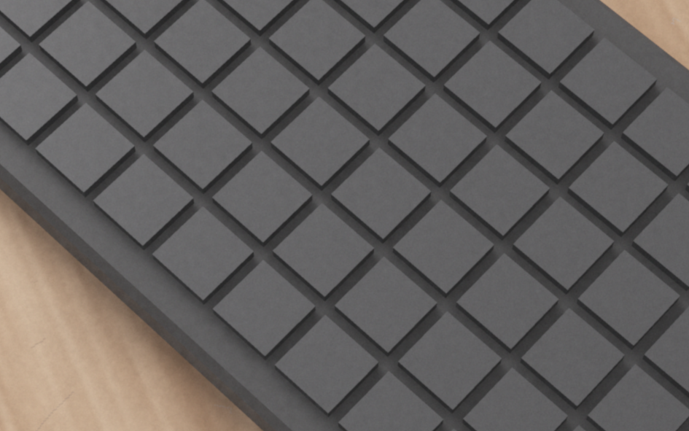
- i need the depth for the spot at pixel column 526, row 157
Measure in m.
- 0.449 m
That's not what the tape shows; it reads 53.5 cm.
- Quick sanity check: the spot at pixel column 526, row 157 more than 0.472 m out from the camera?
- yes
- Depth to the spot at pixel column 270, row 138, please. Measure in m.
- 0.538 m
